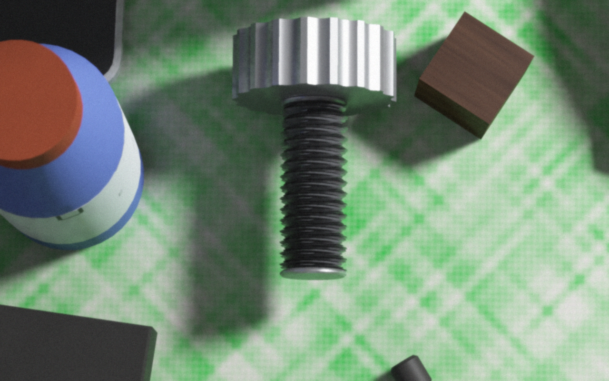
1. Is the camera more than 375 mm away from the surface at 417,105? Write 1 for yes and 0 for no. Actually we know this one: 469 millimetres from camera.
1
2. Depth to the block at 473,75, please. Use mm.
450 mm.
